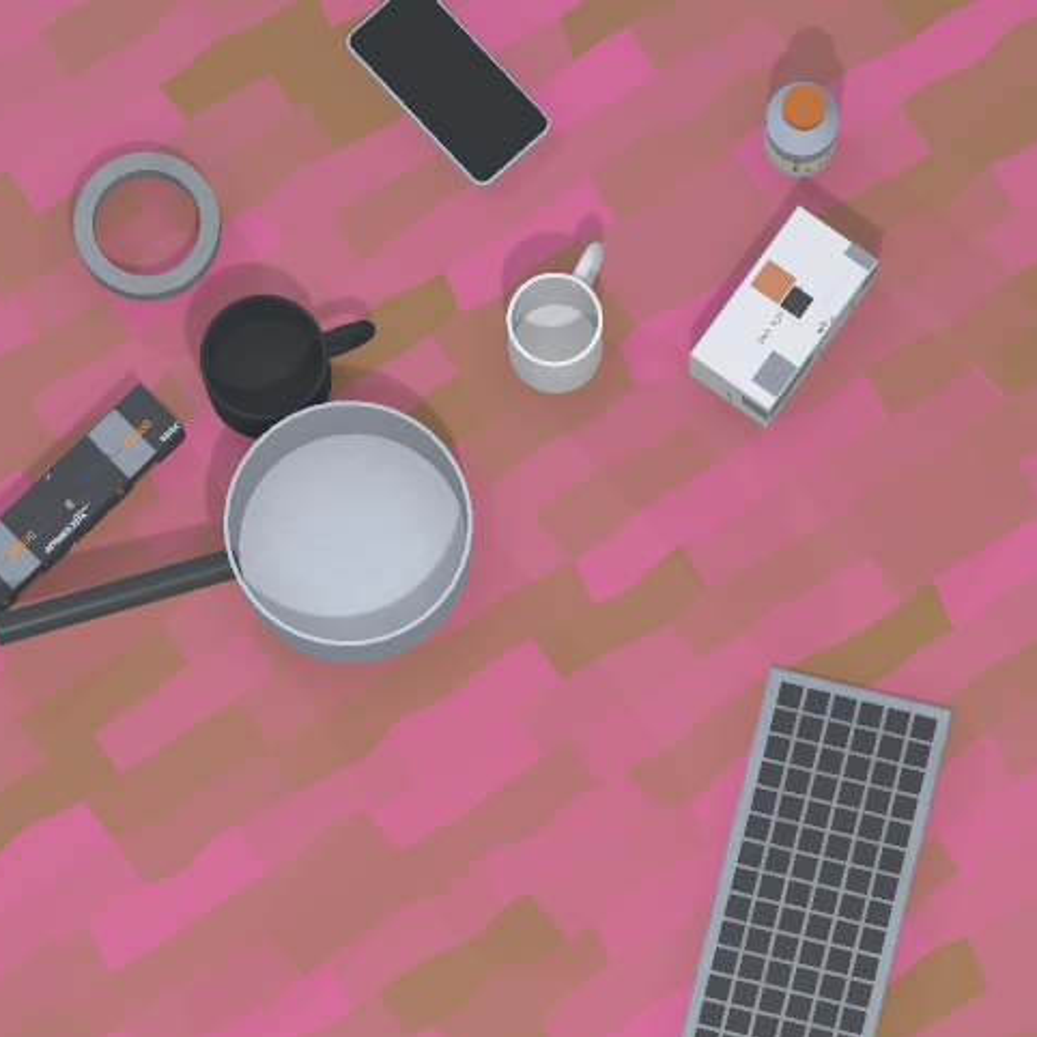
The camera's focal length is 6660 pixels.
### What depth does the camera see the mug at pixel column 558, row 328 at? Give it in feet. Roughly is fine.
Roughly 15 feet.

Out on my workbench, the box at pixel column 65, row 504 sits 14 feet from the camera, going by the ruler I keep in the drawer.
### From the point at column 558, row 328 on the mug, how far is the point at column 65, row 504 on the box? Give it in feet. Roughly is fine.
Roughly 1 foot.

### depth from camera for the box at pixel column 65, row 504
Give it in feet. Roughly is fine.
14 feet.

